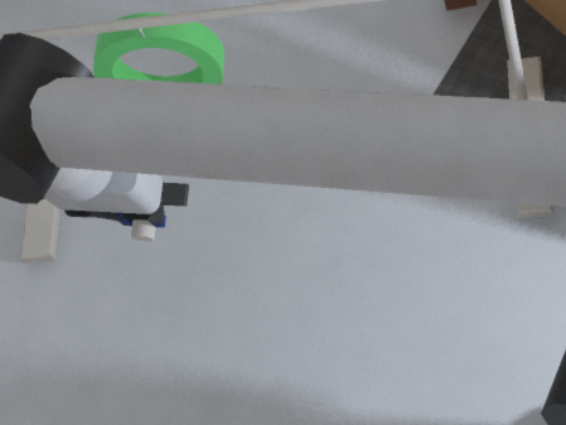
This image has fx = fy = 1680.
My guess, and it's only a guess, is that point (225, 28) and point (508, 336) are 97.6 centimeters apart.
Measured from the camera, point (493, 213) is 144.1 centimeters away.
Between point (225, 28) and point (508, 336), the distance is 43 centimeters.
